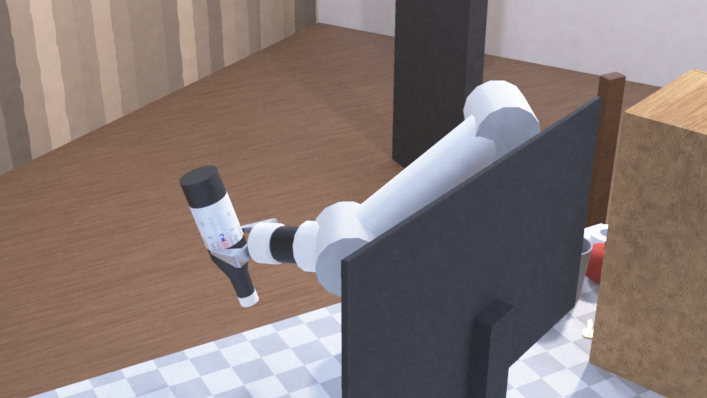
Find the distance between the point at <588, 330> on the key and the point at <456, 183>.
Looks like 432 mm.

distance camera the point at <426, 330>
Maybe 1104 mm.

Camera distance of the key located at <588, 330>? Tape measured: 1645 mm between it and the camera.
The camera is 1645 mm from the key located at <588, 330>.

